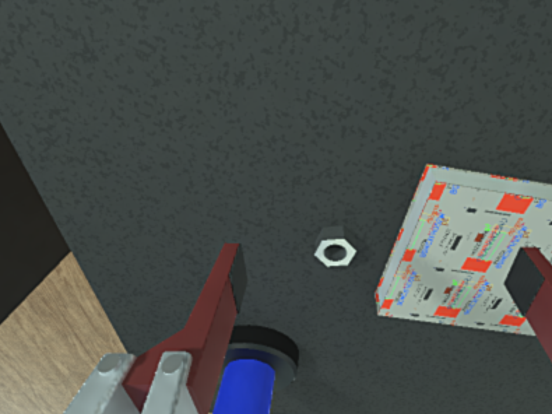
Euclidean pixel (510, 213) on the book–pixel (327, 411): 0.351 m
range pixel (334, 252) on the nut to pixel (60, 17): 0.21 m
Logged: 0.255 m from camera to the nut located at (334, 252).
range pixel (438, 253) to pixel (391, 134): 0.095 m
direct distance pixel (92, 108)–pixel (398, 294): 0.256 m
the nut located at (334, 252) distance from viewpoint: 0.255 m
